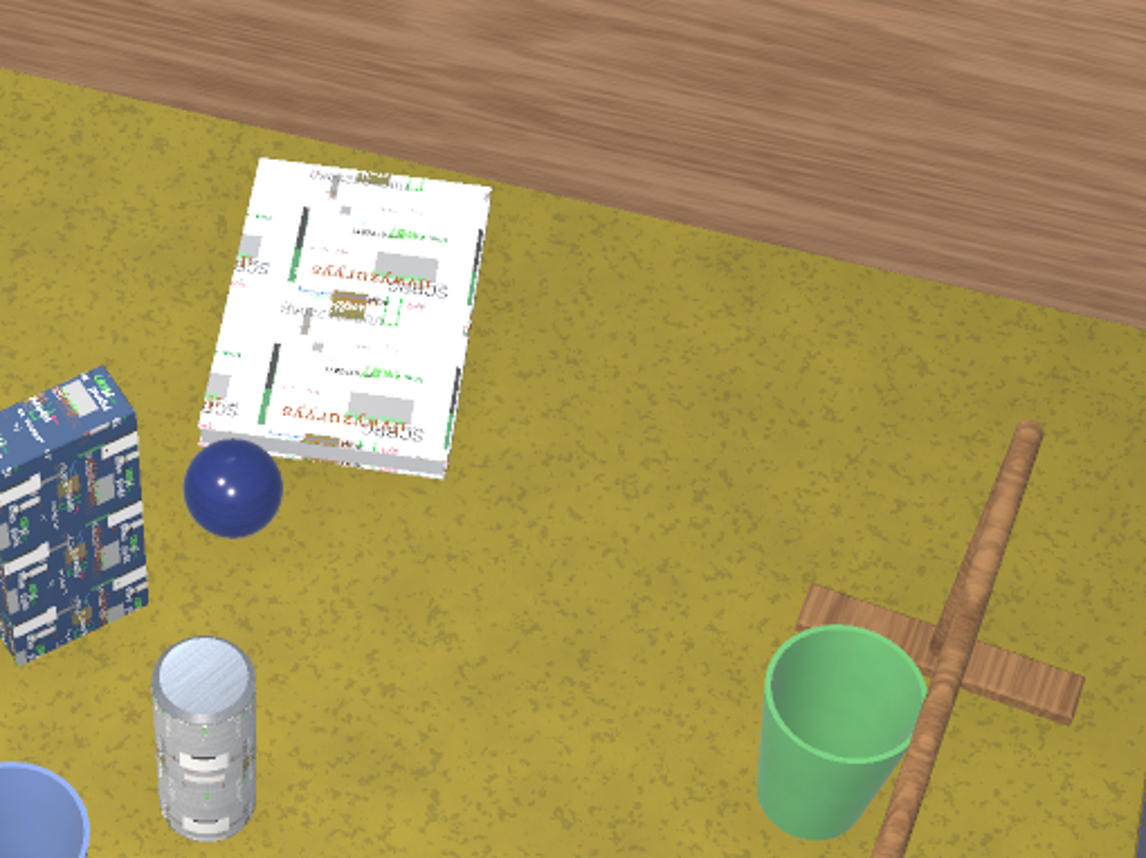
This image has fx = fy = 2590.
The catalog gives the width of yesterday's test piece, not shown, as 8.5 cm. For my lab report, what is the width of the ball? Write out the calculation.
Depth ≈ 148.2 cm
Edge pixels: (185, 488), (282, 488)
Apparent size = 282 − 185 = 97 px
Real size = depth × apparent size / focal length = 148.2 × 97 / 2590 = 5.6 cm
